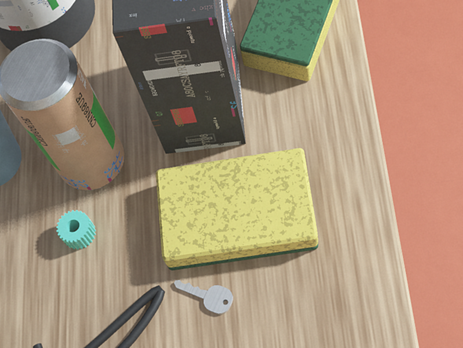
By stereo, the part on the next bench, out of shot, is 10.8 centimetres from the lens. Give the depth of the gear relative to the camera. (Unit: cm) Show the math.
Real span ≈ 2.4 cm
Edge pixels: (63, 241), (88, 218)
Apparent span = √((88 − 63)² + (241 − 218)²) = 34 px
Focal length ≈ 820 px
Distance = focal length × real span / apparent span = 820 × 2.4 / 34 = 57.9 cm
